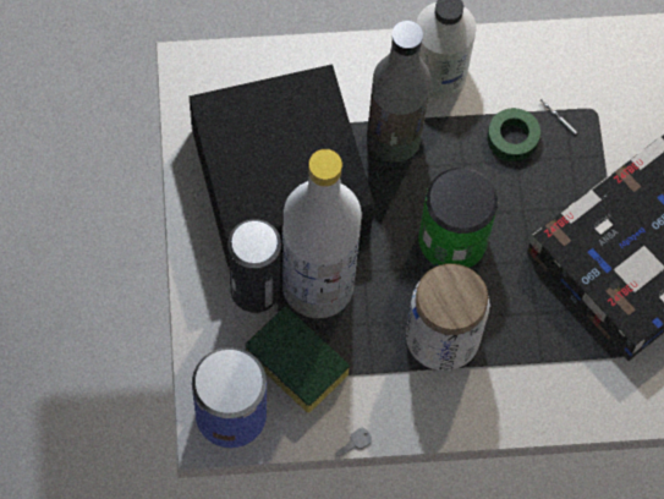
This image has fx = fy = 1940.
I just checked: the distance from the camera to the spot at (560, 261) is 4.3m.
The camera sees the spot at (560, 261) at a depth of 4.3m.
